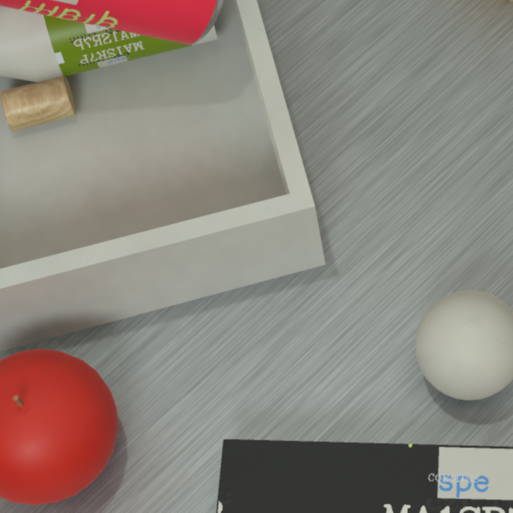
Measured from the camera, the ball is 74.8 centimetres away.
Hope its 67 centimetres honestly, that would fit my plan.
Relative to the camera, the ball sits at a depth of 74.8 centimetres.
